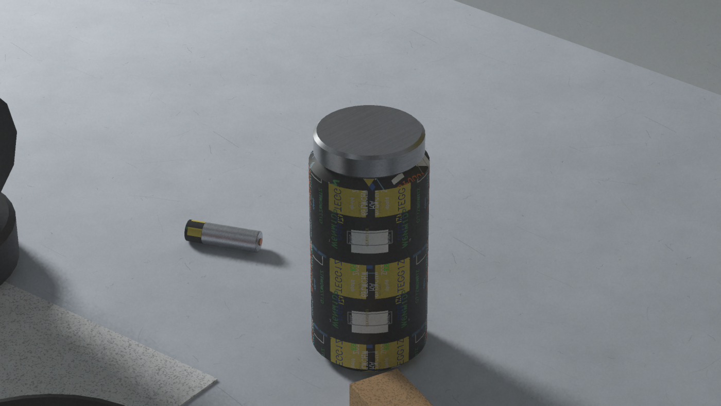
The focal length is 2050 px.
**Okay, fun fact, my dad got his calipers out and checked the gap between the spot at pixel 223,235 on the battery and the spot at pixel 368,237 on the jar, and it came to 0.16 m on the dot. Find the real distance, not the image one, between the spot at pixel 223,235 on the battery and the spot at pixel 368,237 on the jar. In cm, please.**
16cm.

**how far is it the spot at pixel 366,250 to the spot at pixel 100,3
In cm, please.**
47.8cm.

